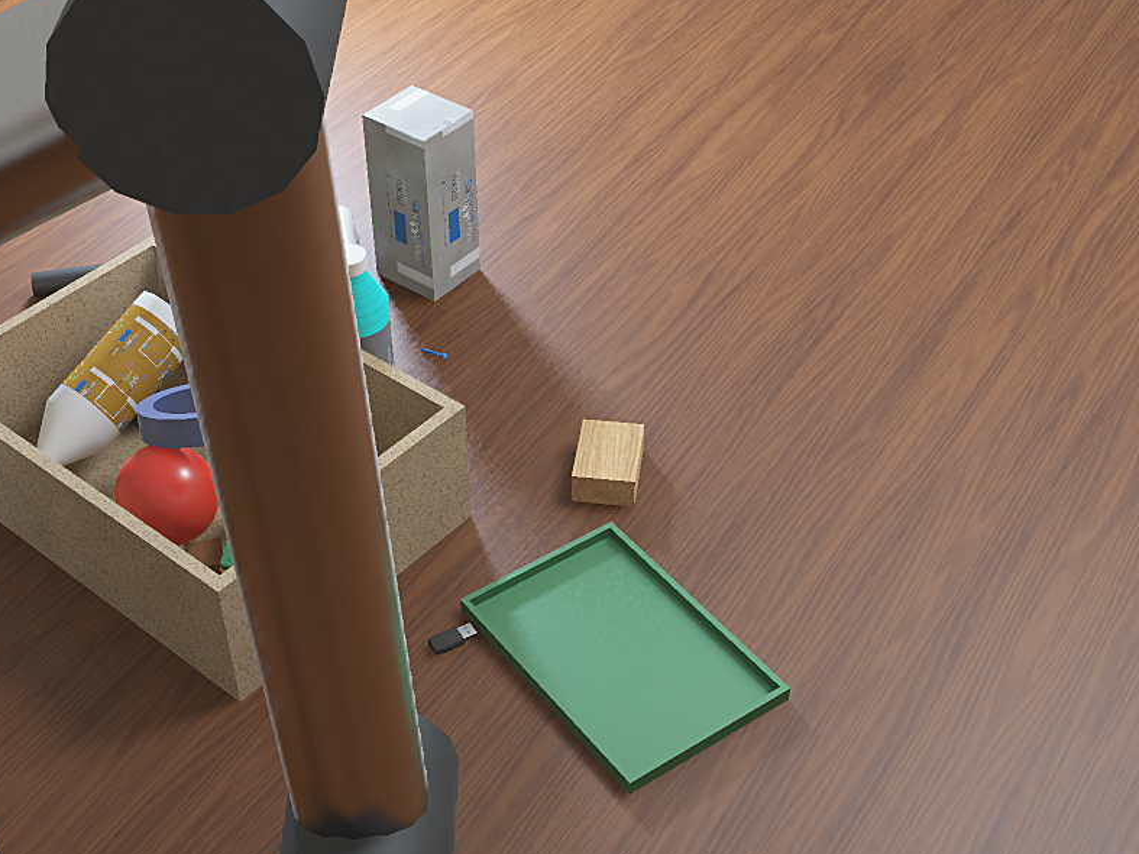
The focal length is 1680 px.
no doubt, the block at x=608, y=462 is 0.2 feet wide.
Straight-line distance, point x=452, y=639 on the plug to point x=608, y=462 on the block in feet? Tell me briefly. It comes to 0.8 feet.
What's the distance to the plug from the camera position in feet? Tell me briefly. Depth: 4.8 feet.
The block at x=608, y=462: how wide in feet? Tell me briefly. It's 0.2 feet.
